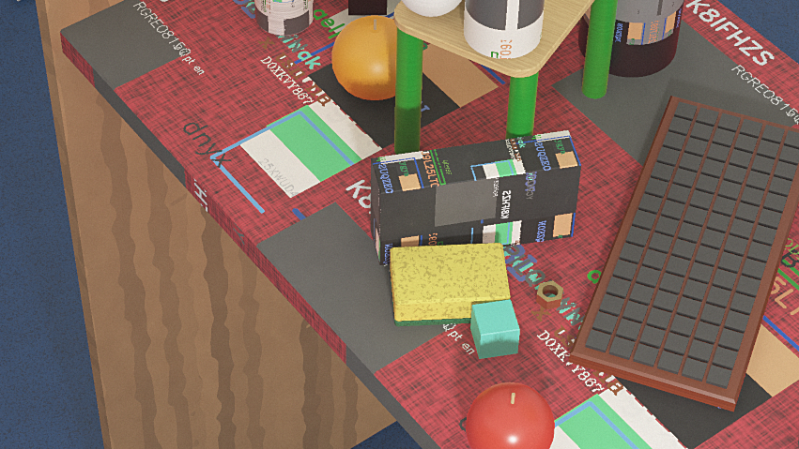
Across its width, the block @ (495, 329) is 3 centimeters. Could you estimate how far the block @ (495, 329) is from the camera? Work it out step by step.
Real size = 3.0 cm, as given
Opposite edges: (472, 332), (517, 325)
Apparent size = √((517 − 472)² + (332 − 325)²) = 46 px
Focal length ≈ 2020 px
Distance = focal length × real size ÷ apparent size = 2020 × 3.0 ÷ 46 = 131.7 cm
